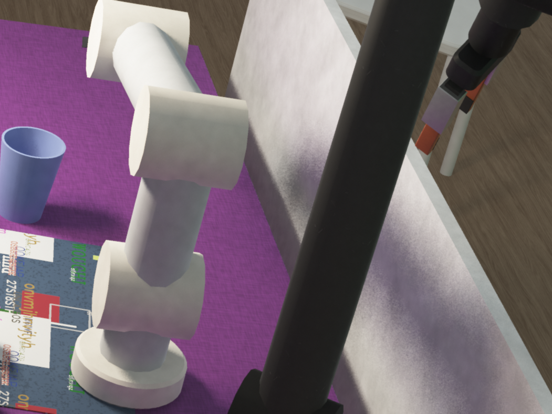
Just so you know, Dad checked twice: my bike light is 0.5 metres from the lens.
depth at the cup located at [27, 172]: 2.5 metres
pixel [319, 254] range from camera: 1.9 metres
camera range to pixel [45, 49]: 3.1 metres
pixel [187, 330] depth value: 2.3 metres
